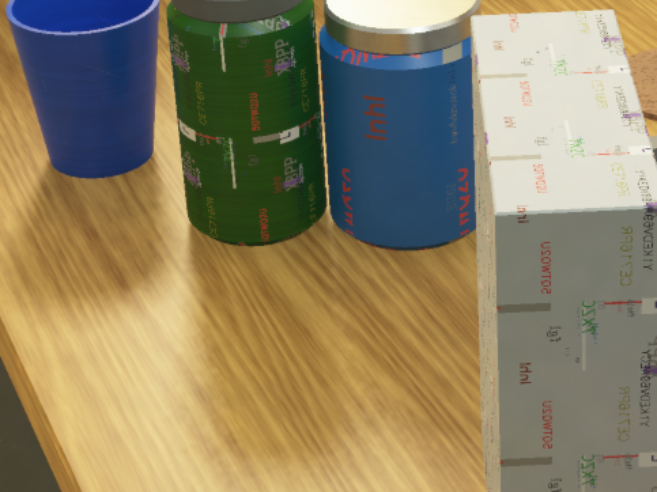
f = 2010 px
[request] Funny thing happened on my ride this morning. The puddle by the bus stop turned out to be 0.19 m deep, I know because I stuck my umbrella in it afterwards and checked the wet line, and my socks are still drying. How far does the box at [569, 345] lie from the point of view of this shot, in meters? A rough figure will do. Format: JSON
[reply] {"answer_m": 0.69}
